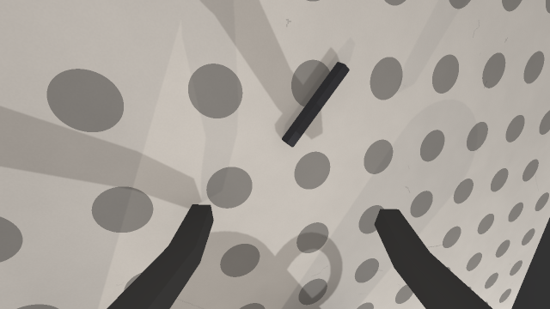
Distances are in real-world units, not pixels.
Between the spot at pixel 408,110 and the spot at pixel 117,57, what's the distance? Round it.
roughly 0.17 metres
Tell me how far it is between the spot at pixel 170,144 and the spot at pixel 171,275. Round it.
roughly 0.06 metres
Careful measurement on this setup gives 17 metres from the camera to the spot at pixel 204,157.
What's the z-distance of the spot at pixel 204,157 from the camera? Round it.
I think there's been a mix-up: it looks like 0.11 metres, not 17 metres.
